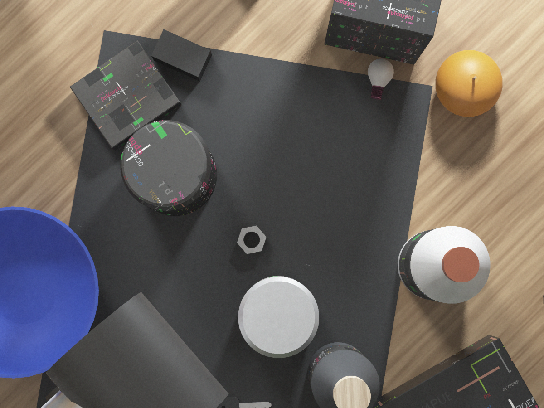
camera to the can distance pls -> about 115.9 cm
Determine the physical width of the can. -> about 7.3 cm
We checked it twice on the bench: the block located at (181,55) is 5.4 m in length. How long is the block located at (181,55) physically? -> 5.4 m can't be right. It looks like about 5.4 cm.
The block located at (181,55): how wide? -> about 3.2 cm
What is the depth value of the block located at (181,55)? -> about 125.1 cm
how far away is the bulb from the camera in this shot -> about 125.6 cm
